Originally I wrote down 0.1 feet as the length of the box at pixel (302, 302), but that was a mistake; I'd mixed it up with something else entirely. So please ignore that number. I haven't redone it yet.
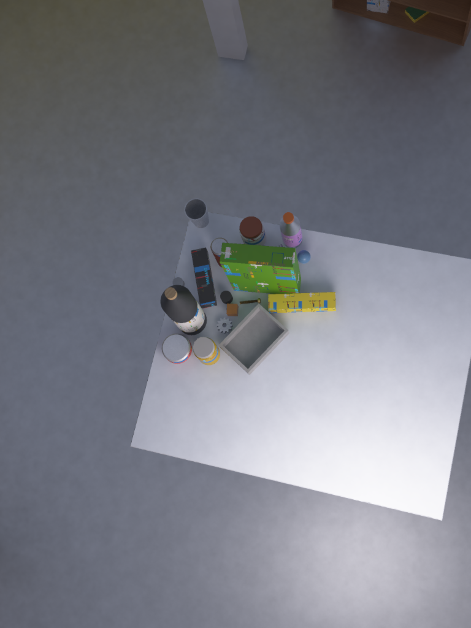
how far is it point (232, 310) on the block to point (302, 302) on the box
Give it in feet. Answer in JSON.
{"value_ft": 0.7}
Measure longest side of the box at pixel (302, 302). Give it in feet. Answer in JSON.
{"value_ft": 0.6}
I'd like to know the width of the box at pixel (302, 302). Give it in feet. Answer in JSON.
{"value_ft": 0.2}
